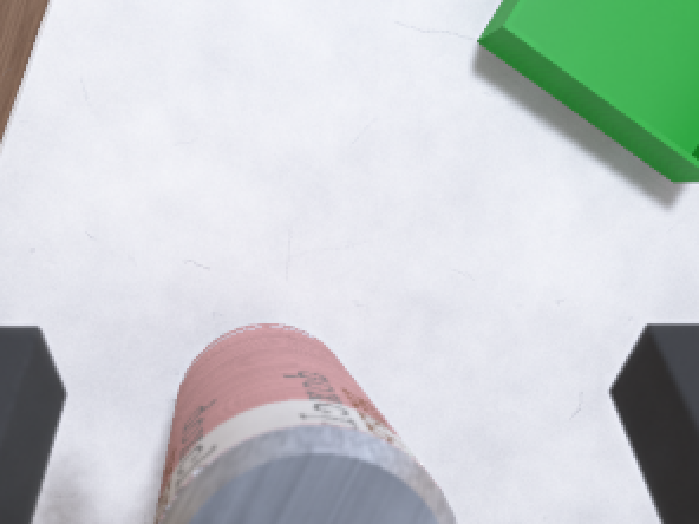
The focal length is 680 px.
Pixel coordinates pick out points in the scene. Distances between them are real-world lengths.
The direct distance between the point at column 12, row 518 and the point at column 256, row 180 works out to 17cm.
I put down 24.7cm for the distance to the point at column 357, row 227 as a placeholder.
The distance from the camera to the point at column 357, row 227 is 25.4cm.
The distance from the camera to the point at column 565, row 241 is 27.1cm.
